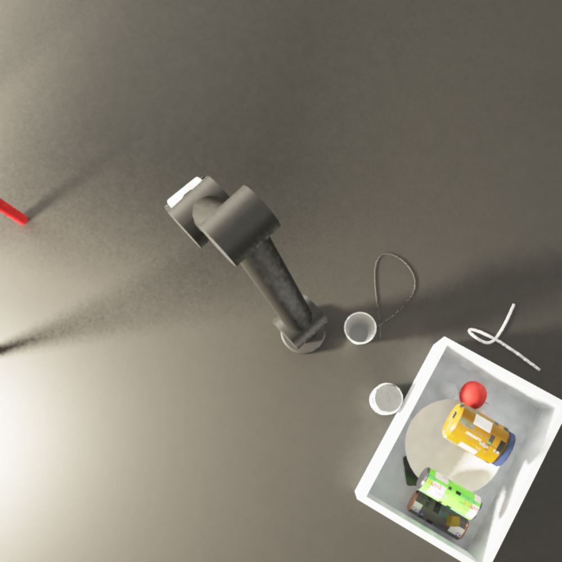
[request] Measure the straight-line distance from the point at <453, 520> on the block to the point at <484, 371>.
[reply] It's about 0.34 m.
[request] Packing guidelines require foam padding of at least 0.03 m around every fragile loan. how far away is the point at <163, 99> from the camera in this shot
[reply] Close to 1.88 m.
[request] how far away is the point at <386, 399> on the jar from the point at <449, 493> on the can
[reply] Somewhere around 0.24 m.
